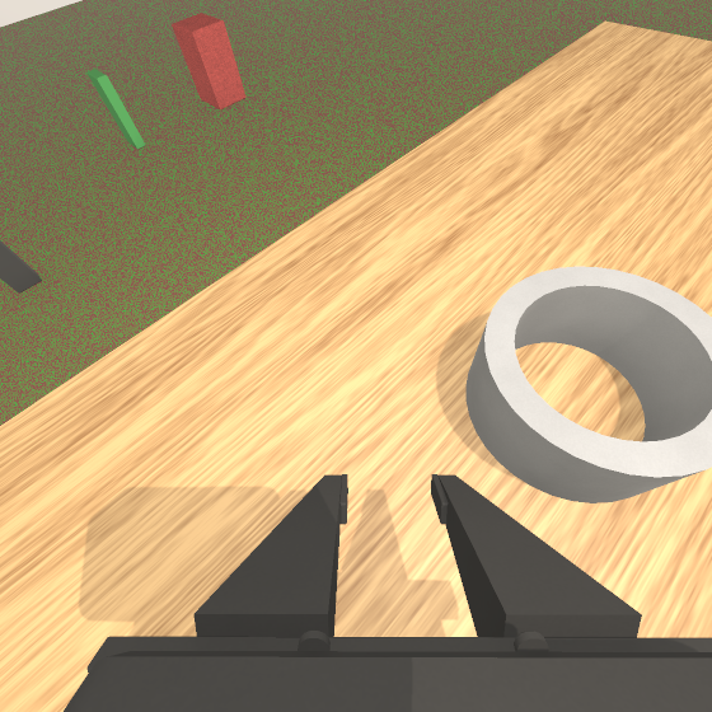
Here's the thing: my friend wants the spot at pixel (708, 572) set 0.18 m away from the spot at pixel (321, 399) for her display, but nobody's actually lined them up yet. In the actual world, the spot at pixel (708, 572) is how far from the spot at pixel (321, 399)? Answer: 0.185 m
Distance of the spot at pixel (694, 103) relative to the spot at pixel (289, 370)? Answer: 0.438 m
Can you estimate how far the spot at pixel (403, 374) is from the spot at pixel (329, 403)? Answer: 0.045 m
